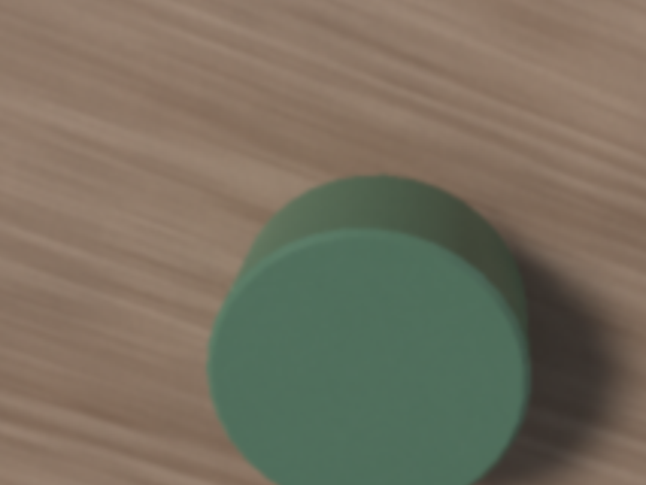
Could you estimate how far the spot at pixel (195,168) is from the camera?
19.4 centimetres
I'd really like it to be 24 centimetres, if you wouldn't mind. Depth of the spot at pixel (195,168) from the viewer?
19.4 centimetres
